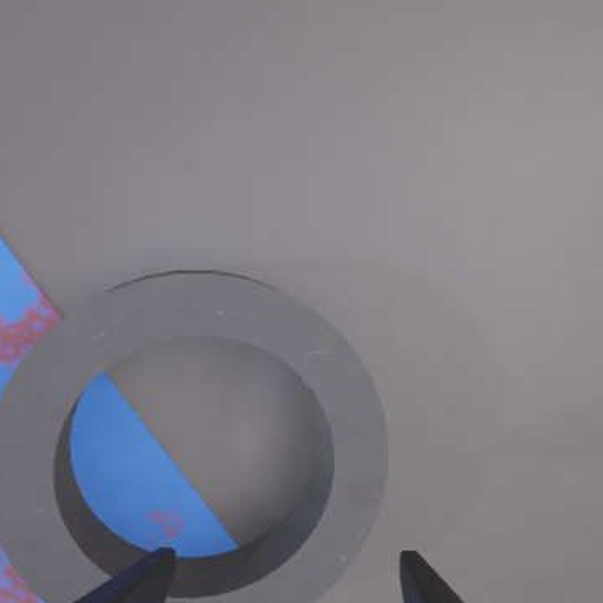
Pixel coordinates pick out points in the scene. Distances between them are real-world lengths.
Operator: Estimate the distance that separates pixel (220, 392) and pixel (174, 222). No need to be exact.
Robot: About 5 cm.
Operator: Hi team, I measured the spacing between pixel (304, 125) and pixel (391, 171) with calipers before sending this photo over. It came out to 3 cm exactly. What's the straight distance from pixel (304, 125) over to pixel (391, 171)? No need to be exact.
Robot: 3 cm.
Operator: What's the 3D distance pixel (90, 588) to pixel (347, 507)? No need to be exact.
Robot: About 7 cm.
